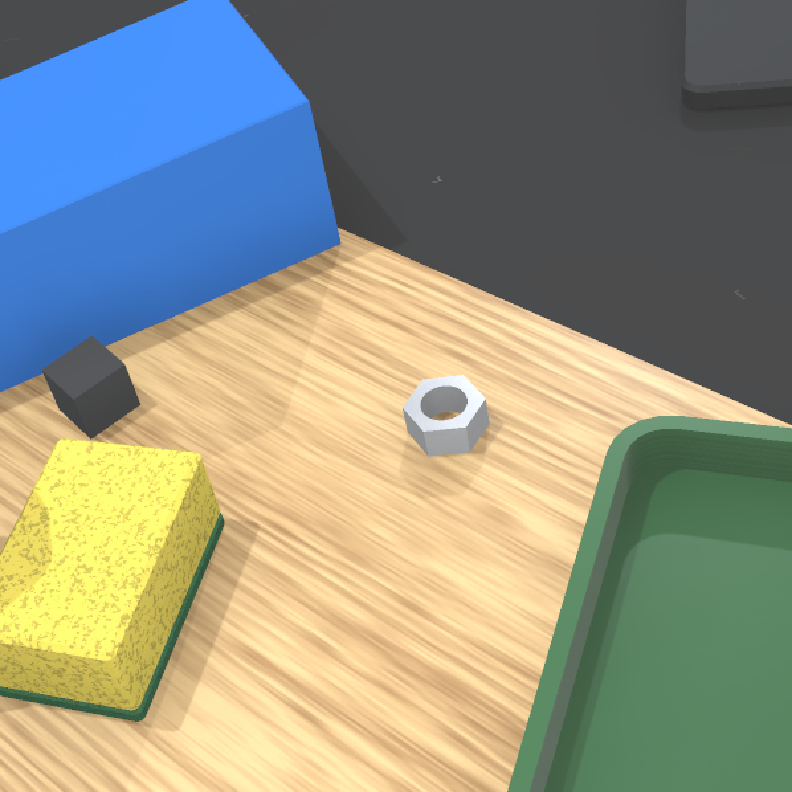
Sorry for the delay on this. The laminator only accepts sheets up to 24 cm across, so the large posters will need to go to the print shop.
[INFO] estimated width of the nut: 2.9 cm
